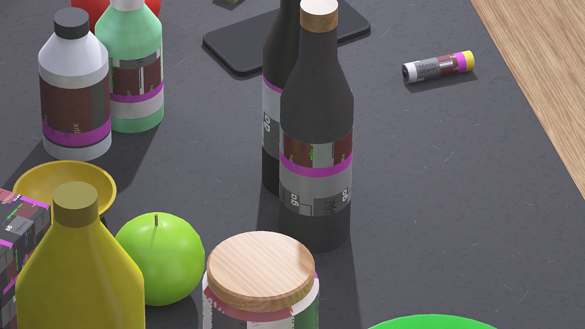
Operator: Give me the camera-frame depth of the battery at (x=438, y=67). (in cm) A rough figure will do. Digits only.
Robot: 233
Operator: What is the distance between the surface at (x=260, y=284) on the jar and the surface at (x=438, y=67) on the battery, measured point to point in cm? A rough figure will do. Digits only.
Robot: 48
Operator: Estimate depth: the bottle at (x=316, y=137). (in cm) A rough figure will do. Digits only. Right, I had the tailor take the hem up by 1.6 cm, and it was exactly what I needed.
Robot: 207
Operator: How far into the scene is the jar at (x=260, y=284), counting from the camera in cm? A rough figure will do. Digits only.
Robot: 192
